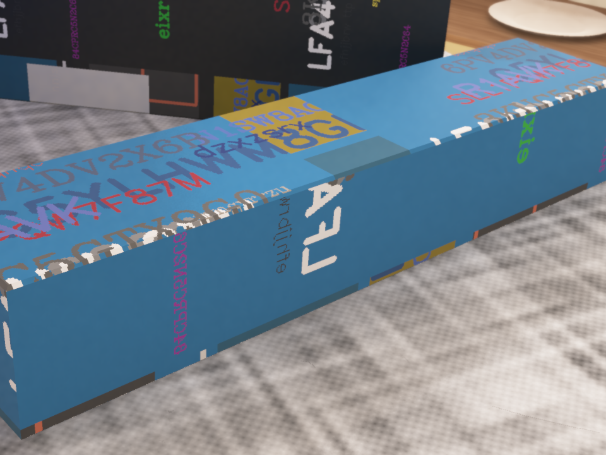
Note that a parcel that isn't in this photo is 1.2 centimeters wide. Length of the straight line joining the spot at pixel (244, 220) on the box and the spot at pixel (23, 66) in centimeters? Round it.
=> 17
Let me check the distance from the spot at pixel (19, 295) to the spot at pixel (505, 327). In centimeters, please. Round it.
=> 12
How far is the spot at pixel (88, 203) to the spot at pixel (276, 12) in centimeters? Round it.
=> 14
